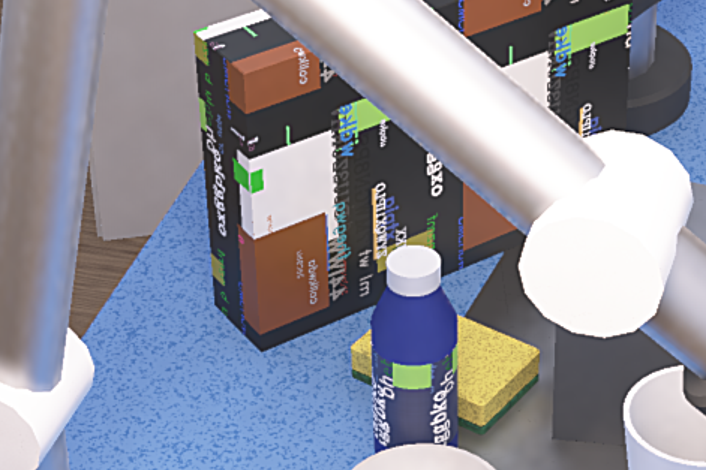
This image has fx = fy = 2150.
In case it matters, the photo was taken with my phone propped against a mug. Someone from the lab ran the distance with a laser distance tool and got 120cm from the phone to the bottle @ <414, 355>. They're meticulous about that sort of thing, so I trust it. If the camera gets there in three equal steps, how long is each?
40cm.
